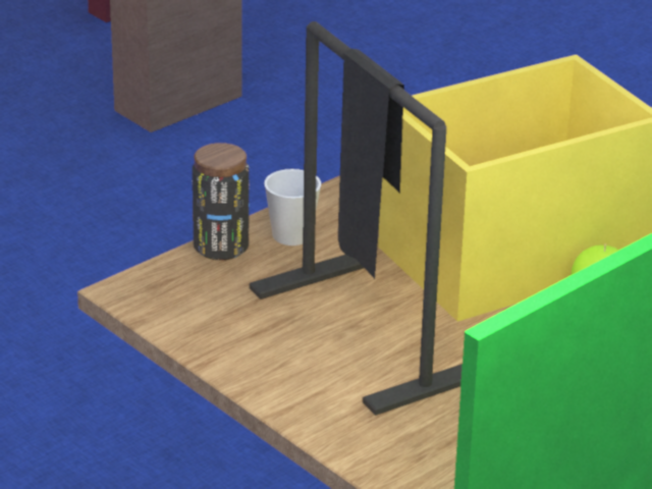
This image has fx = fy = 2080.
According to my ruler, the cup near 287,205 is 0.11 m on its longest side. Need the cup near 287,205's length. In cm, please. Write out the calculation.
Actual size ≈ 11.0 cm (from the question)
So the length is 11.0 cm.
